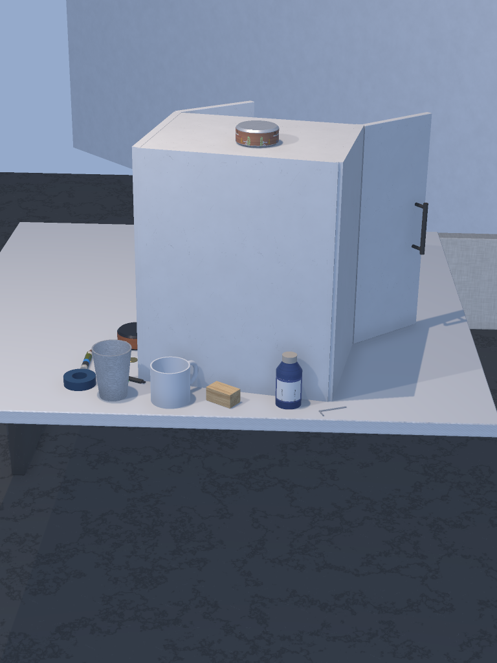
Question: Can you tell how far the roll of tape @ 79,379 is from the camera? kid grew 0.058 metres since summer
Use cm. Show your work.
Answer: Physical size ~ 6.5 cm
Opposite edges: (63, 379), (95, 379)
Apparent size = 95 - 63 = 32 px
Focal length ~ 1190 px
Depth = focal length * physical size / apparent size = 1190 * 6.5 / 32 = 241.7 cm
